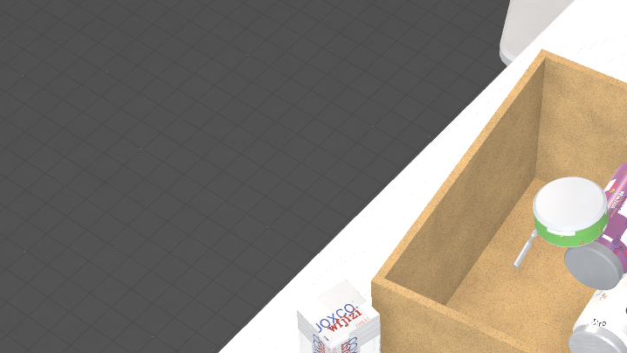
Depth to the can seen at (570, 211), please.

2.12 m

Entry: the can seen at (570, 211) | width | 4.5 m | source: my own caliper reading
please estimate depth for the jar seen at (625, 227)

2.15 m

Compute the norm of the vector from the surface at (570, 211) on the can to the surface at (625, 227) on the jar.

0.07 m

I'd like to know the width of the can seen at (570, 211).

Roughly 0.08 m. The 4.5 m figure must have the wrong number or unit.

